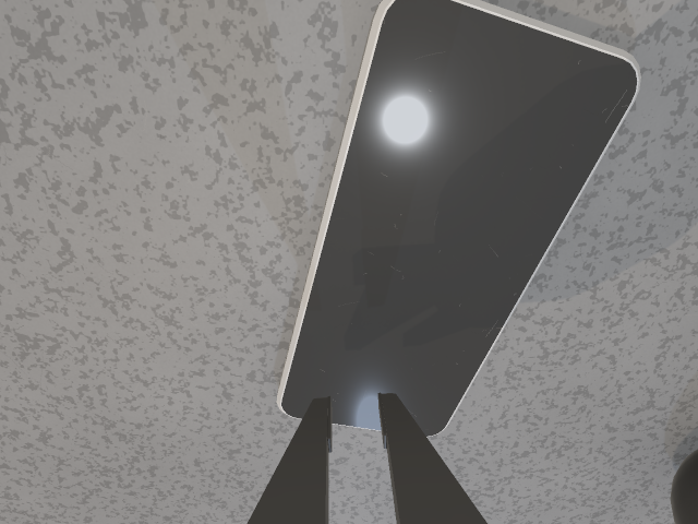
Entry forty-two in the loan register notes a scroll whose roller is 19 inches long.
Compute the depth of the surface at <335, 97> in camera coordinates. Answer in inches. I'd say 4.1 inches.
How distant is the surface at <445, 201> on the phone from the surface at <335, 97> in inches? Around 1.6 inches.
